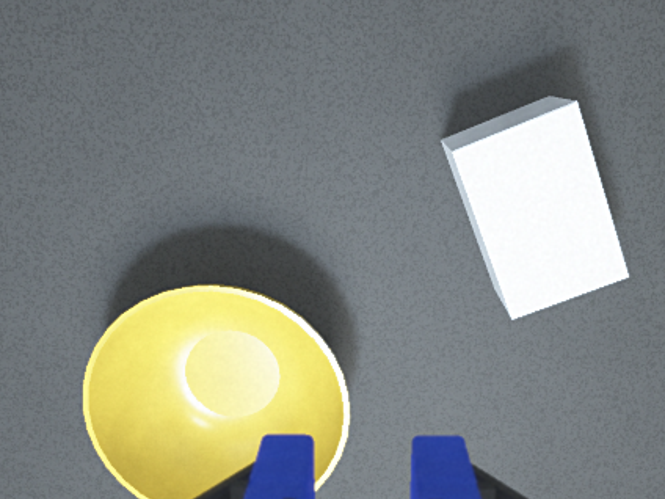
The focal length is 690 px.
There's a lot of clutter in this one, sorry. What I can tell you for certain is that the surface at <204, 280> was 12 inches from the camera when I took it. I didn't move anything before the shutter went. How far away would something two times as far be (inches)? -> 24 inches
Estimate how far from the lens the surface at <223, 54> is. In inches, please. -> 11 inches
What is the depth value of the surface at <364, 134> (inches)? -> 11.2 inches
